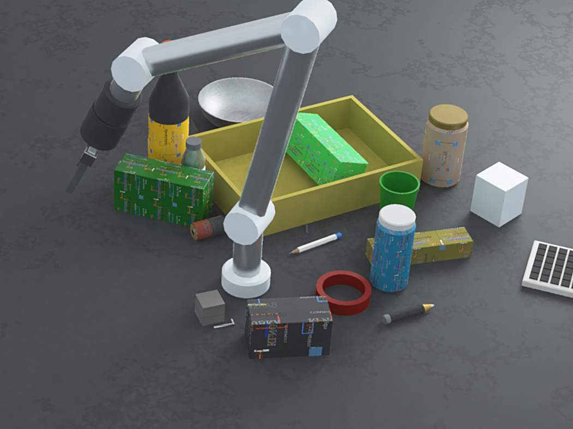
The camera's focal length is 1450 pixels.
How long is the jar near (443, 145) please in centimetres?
Approximately 16cm

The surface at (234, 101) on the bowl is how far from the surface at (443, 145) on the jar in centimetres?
Approximately 49cm

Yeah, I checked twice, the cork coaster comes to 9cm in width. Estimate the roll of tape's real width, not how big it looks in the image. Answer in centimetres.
Approximately 9cm

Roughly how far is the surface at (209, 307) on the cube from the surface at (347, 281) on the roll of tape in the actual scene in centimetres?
Approximately 27cm

